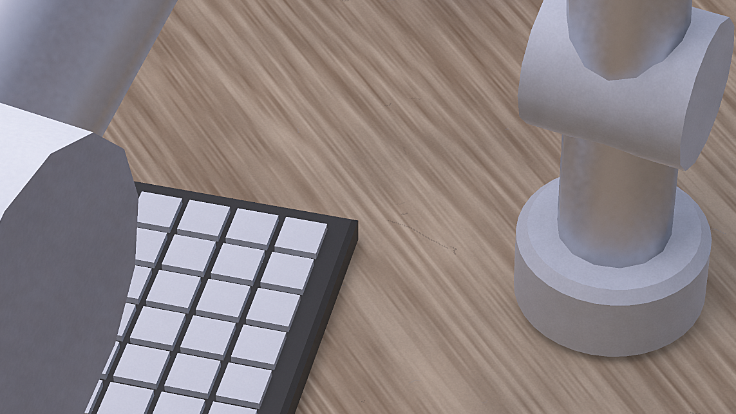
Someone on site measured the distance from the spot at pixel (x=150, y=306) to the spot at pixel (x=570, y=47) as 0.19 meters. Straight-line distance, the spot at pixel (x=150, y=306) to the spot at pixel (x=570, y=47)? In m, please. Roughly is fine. 0.19 meters
